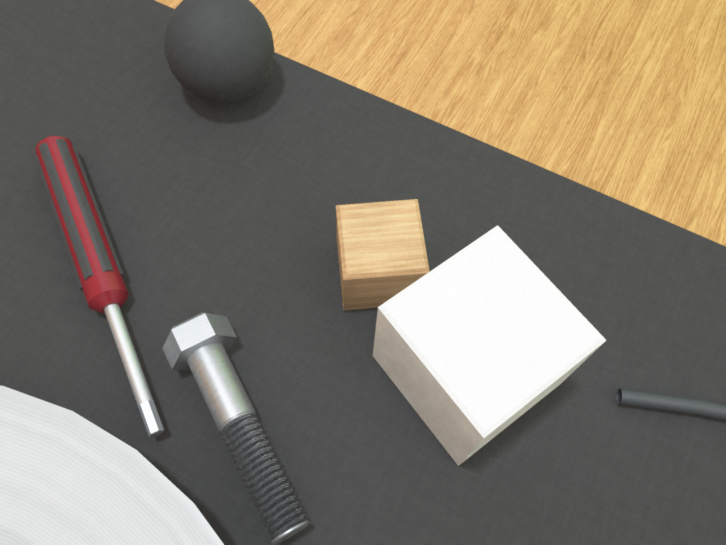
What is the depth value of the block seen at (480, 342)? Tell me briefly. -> I'd estimate 16.9 centimeters.
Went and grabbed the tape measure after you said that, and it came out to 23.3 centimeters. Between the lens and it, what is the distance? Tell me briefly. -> It's 23.3 centimeters, as stated.
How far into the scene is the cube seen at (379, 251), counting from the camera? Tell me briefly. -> 27.4 centimeters from the camera.
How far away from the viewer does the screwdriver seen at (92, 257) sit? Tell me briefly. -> The depth is 29 centimeters.
